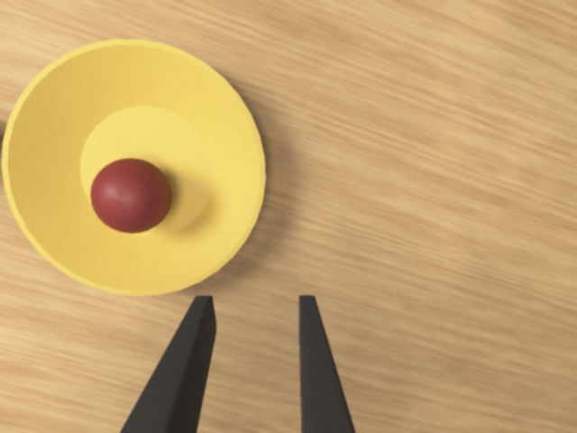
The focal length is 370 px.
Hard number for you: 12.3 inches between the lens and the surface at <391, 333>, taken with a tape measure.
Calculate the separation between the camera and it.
12.3 inches
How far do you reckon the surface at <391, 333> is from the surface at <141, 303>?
about 8.2 inches
